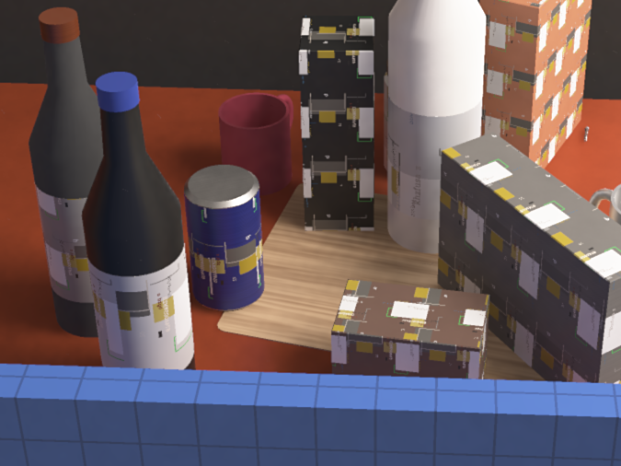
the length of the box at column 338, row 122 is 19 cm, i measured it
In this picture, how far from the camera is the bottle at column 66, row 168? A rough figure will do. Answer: Roughly 101 cm
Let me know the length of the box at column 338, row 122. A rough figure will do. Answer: 19 cm
